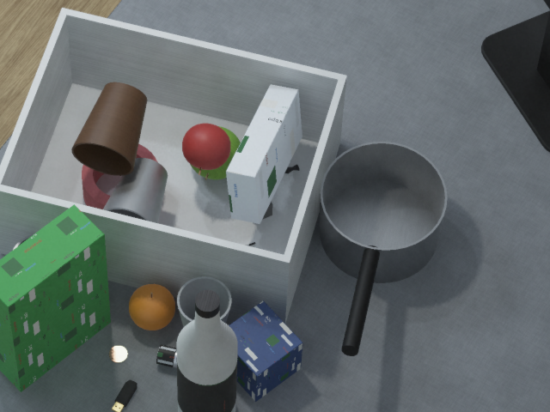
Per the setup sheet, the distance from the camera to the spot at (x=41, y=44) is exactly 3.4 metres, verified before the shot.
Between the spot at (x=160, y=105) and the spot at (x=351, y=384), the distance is 0.4 metres.
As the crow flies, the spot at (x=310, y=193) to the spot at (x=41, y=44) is 1.2 metres.
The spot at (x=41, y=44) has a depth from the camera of 3.4 metres.
